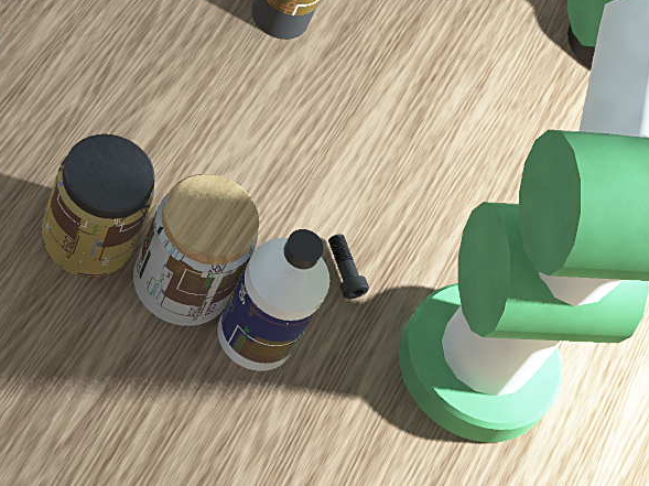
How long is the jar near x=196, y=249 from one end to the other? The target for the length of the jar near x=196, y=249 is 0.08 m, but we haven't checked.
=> 0.14 m.
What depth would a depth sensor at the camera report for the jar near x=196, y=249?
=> 1.41 m.
